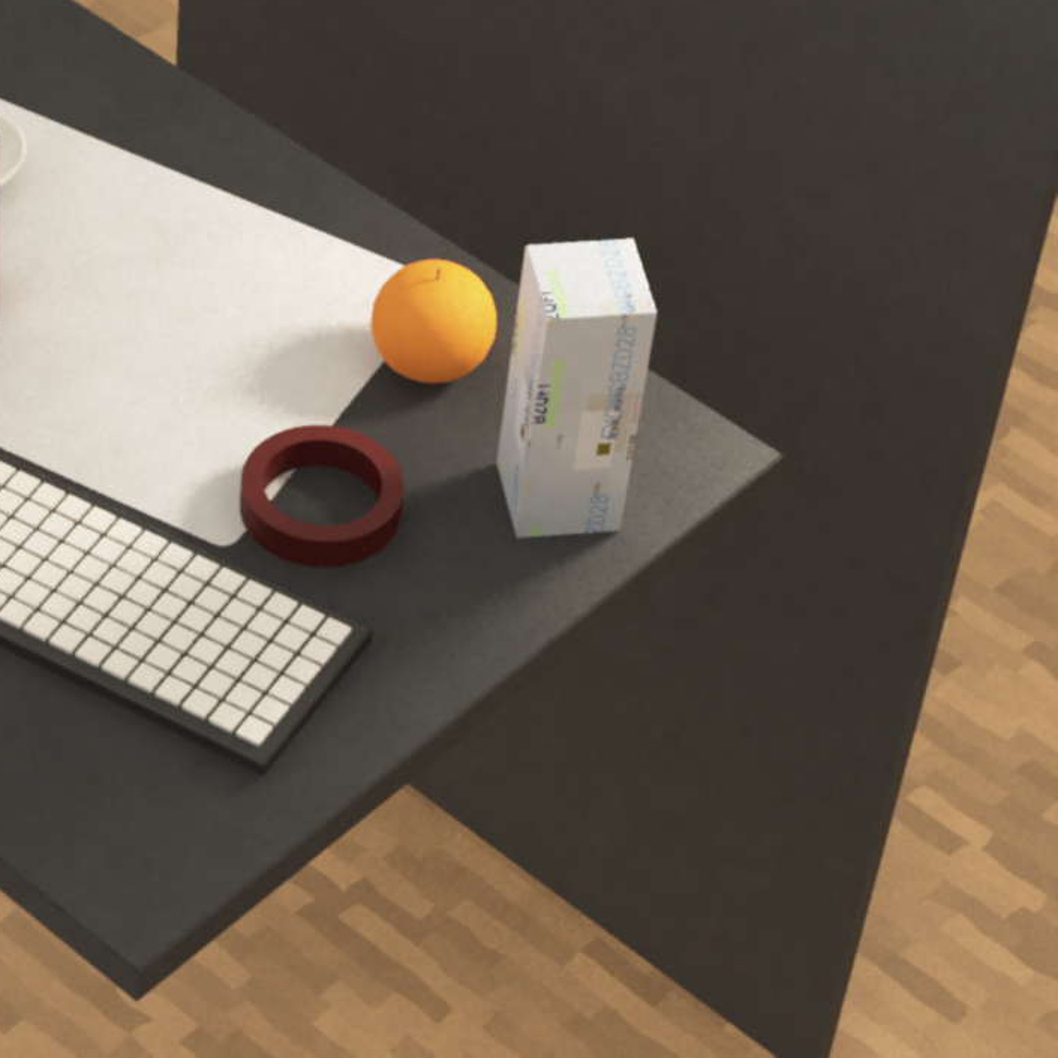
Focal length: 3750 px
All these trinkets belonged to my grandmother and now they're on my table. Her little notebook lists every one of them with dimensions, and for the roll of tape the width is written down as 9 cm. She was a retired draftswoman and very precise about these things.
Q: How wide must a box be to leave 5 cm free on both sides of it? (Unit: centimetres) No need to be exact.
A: 19
